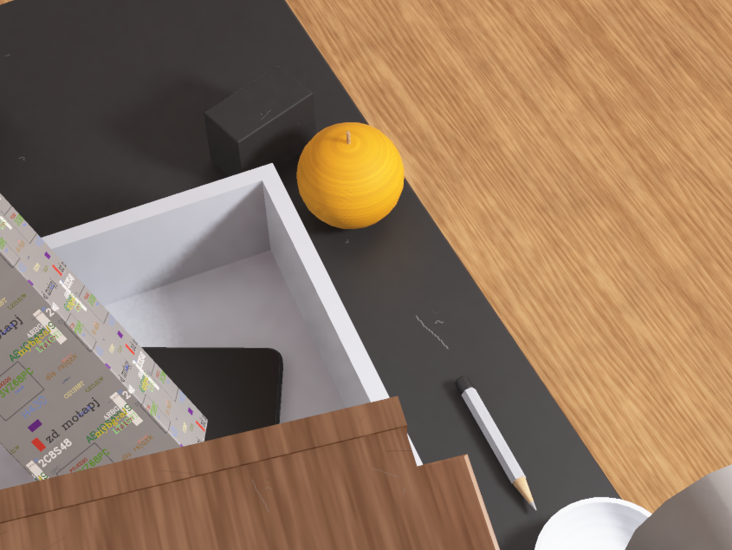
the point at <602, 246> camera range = 228.9 cm
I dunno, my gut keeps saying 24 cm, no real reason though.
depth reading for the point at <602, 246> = 228.9 cm
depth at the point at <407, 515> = 31.9 cm
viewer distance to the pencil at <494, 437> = 102.6 cm
